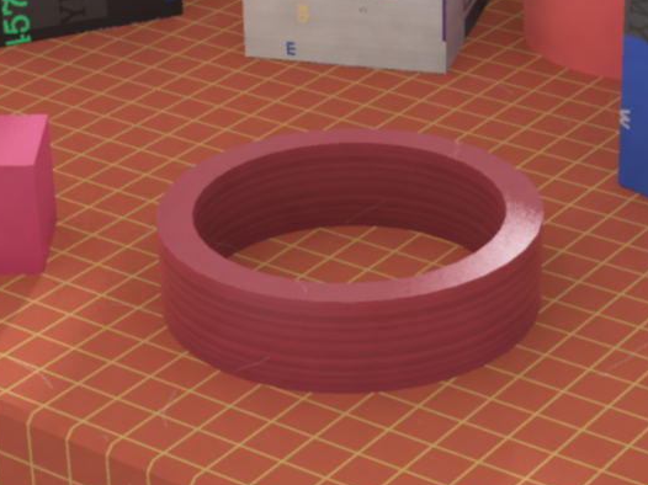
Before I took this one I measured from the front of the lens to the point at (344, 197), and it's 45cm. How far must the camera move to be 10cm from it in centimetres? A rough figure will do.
35cm

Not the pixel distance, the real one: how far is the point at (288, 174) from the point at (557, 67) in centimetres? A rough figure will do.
10cm

